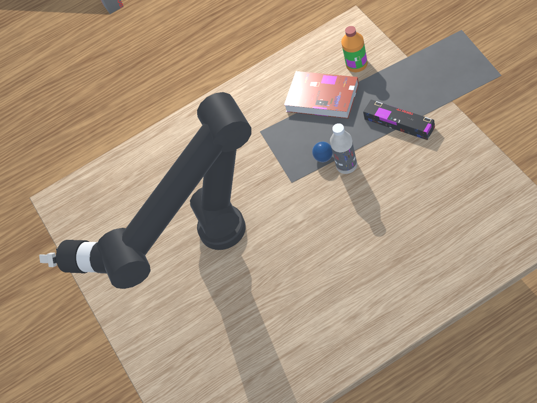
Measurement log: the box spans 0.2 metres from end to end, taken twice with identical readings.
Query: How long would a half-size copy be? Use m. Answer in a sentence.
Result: Going by the figure you gave, it's 0.1 metres.
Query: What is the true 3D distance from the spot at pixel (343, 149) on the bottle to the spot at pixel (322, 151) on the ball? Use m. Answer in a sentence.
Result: It comes to 0.1 metres.
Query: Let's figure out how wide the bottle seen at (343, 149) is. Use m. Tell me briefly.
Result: 0.06 metres
